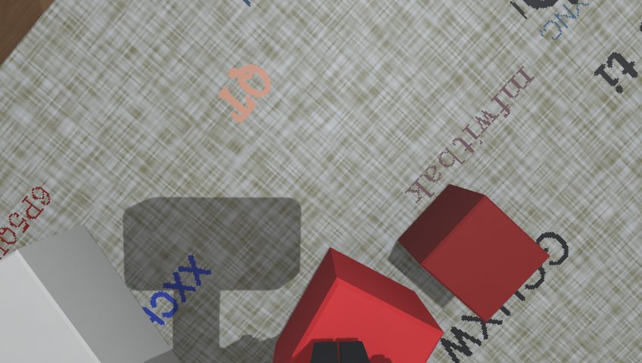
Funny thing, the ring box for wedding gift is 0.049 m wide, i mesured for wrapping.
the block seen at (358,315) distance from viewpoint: 0.121 m
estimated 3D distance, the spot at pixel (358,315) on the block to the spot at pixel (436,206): 0.056 m
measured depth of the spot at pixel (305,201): 0.153 m
